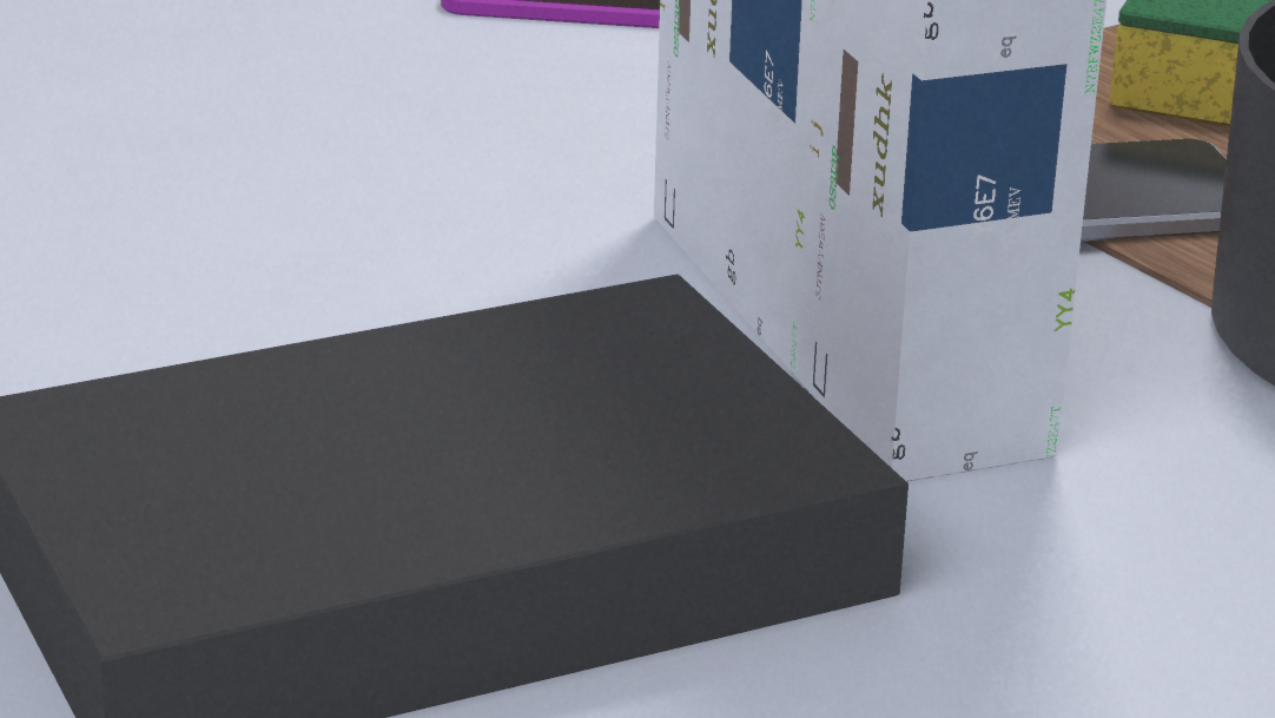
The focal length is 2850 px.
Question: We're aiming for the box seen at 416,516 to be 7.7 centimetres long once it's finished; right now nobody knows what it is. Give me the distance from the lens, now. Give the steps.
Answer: True span ≈ 23.2 cm
Edge pixels: (14, 598), (823, 406)
Span in the image = √((823 − 14)² + (598 − 406)²) = 831 px
Depth = focal length × true span ÷ span in the image = 2850 × 23.2 ÷ 831 = 79.6 cm
